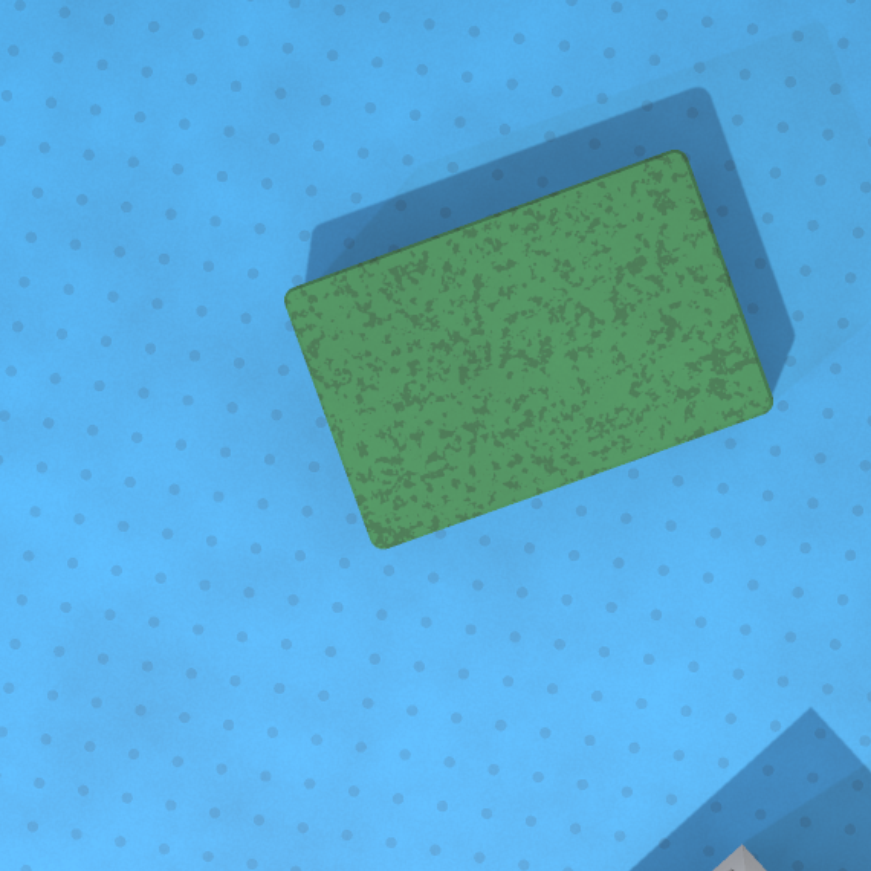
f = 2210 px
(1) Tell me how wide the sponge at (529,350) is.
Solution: 7.2 cm.
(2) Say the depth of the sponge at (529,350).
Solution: 57.2 cm.
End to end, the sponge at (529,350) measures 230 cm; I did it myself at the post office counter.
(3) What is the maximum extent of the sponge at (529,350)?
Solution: About 11 cm, going by the photo. Is 230 cm a typo?
